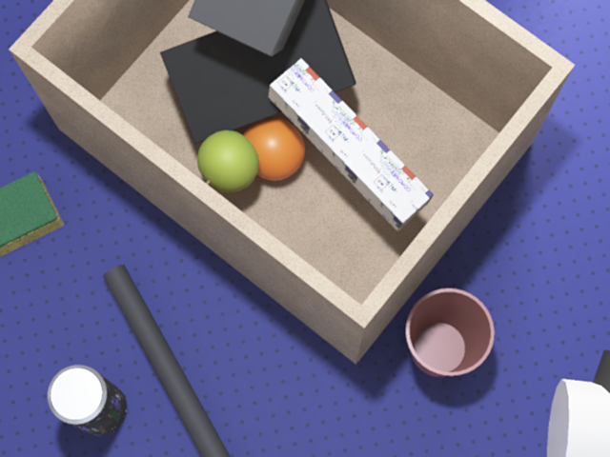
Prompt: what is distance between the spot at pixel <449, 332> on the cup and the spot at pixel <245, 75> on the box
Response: about 32.9 cm

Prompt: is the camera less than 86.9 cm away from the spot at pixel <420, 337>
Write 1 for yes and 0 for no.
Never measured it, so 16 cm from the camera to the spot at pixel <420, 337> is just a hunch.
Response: 0

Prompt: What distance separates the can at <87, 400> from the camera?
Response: about 110 cm

